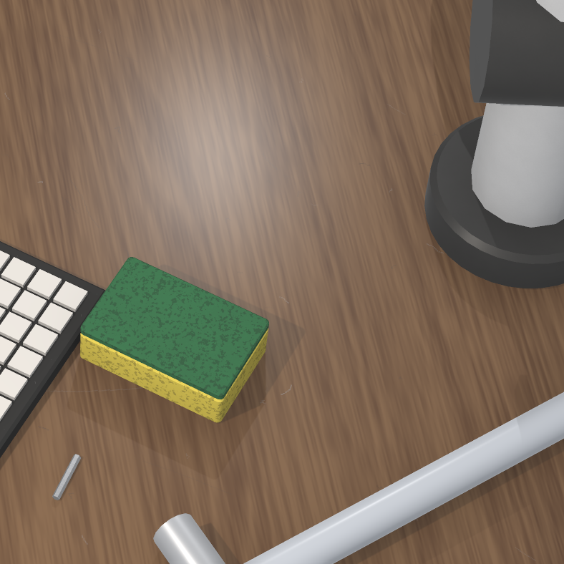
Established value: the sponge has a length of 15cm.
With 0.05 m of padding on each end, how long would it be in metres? 0.25 m
